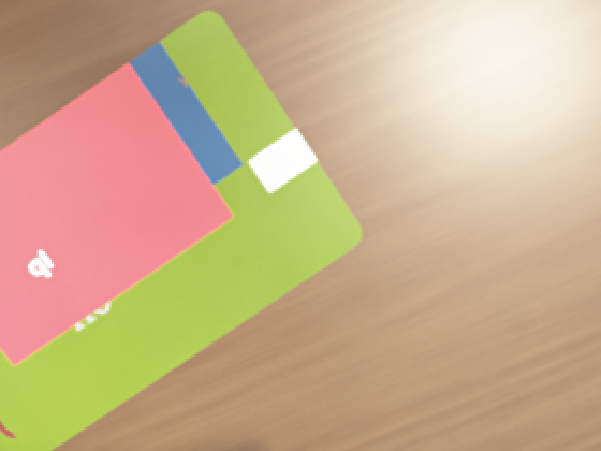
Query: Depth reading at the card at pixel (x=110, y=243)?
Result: 16.7 cm.
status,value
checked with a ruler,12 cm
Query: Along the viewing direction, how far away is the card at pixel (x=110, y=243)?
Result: 12 cm.
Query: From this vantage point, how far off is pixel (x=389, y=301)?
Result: 12.6 cm.
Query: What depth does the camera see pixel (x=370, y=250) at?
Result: 12.4 cm.
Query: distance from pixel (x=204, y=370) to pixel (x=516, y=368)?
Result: 4.6 cm.
